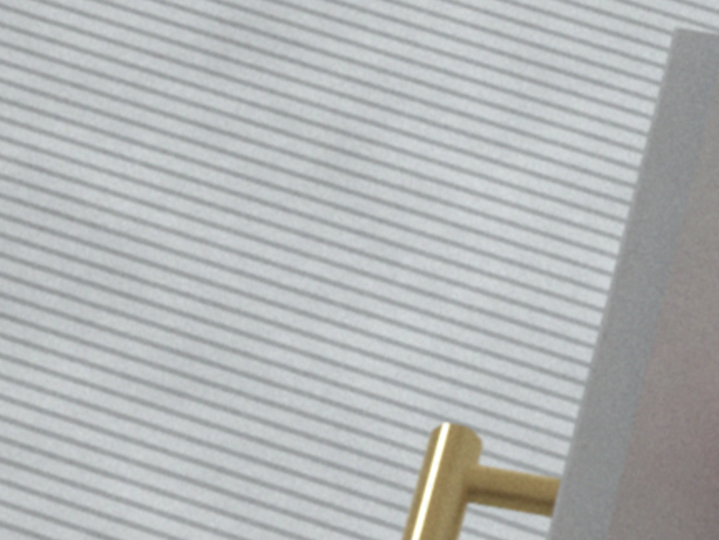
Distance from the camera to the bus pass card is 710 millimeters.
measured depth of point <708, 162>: 1163 millimeters.
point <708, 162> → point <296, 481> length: 818 millimeters.
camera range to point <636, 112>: 2091 millimeters.
